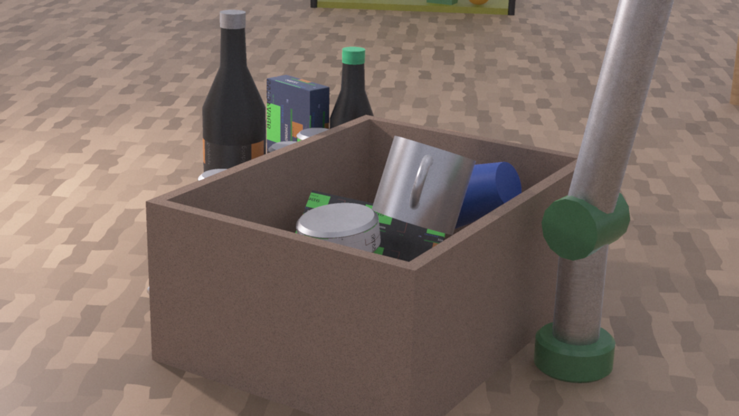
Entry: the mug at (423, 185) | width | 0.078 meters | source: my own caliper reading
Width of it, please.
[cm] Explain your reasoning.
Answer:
Real size = 7.8 cm (as stated)
Answer: 7.8 cm
